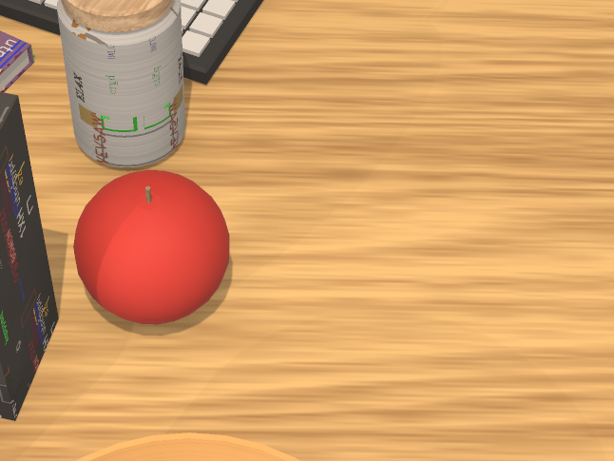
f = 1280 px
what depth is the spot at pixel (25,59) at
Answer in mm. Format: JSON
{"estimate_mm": 811}

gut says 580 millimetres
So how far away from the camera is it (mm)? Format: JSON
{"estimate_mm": 811}

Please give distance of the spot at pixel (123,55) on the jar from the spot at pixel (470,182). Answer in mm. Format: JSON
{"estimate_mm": 224}

